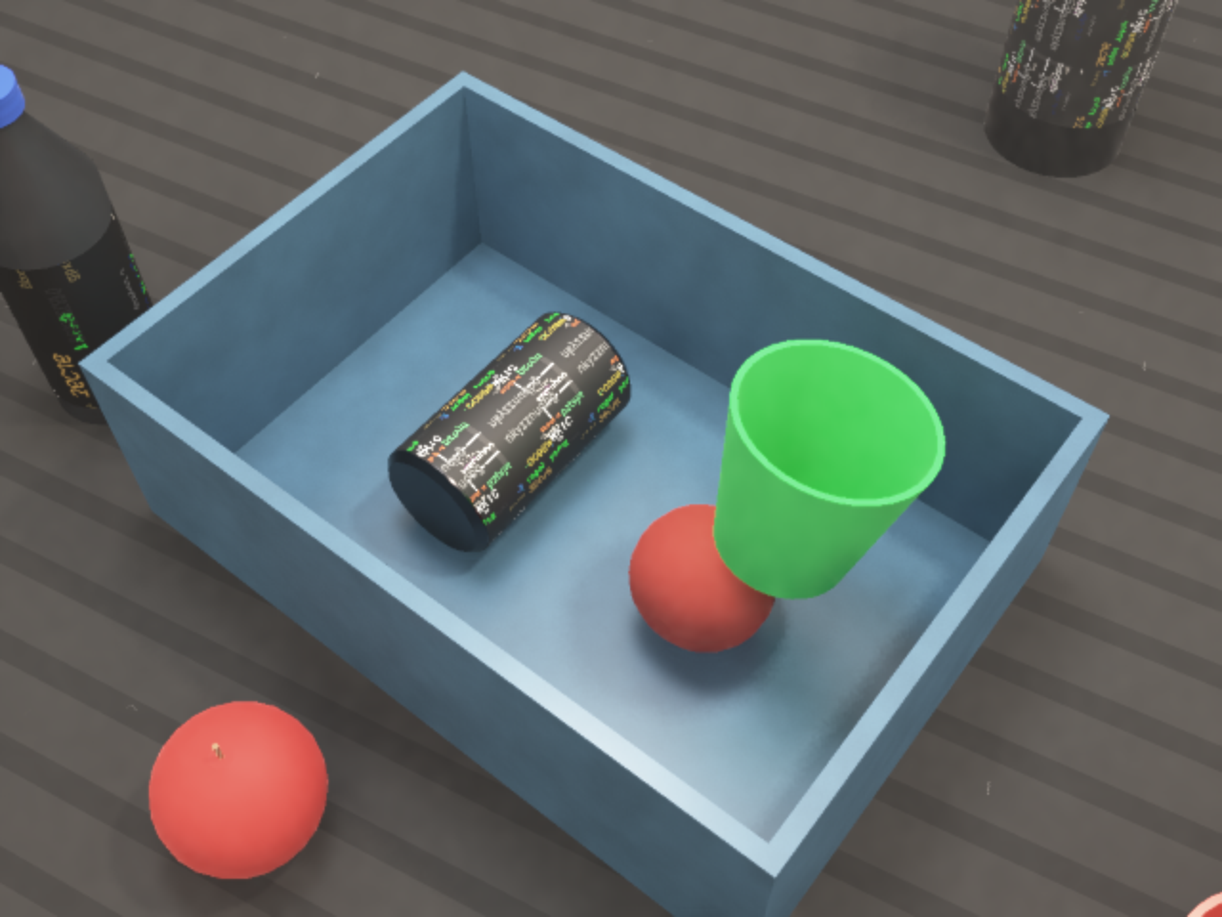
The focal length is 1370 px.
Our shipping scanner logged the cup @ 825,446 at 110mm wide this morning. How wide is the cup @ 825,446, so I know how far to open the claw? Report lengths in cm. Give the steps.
Actual span ≈ 11.0 cm (from the question)
So the width is 11.0 cm.
